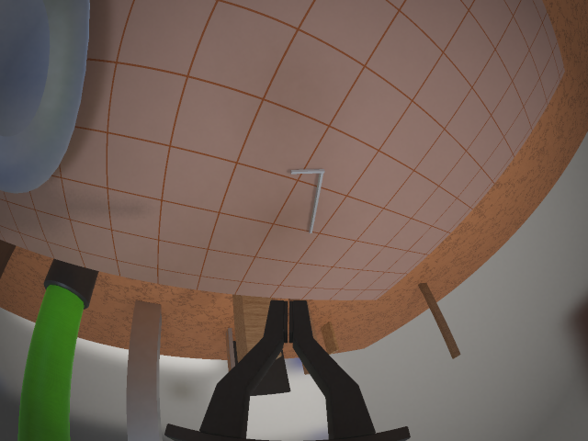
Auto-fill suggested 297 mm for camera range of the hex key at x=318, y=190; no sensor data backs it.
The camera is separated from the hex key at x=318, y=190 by 216 mm.
